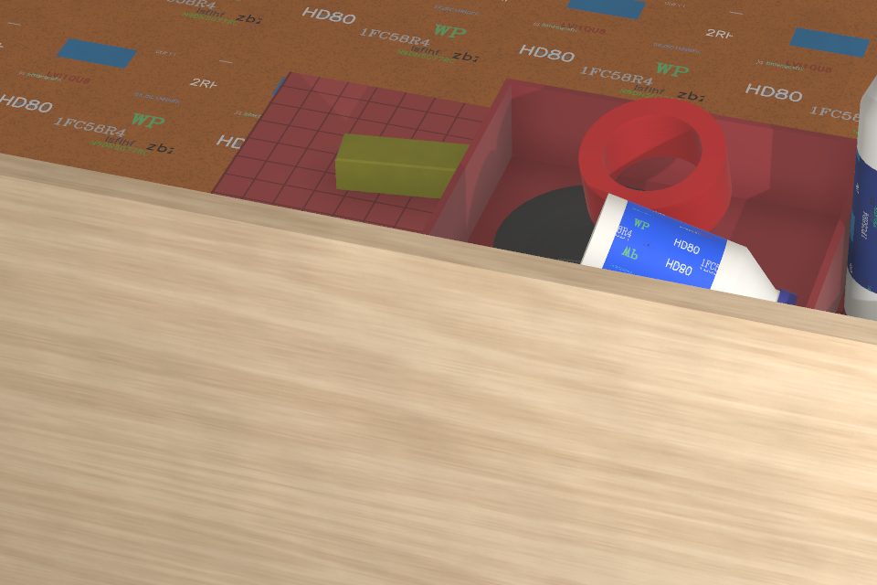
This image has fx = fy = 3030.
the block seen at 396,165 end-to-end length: 0.1 metres.
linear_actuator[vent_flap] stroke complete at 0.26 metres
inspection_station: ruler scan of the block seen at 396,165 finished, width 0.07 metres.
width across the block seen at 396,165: 0.07 metres.
